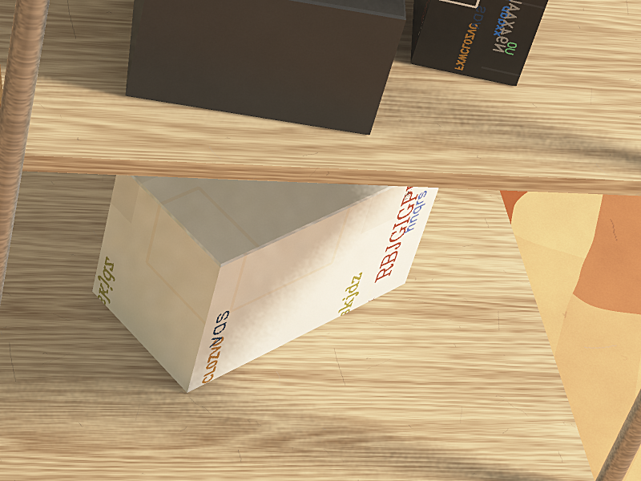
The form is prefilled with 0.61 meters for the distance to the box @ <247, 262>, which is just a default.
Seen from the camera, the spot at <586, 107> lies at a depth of 0.76 meters.
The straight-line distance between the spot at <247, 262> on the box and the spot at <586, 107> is 0.15 meters.
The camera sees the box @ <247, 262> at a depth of 0.83 meters.
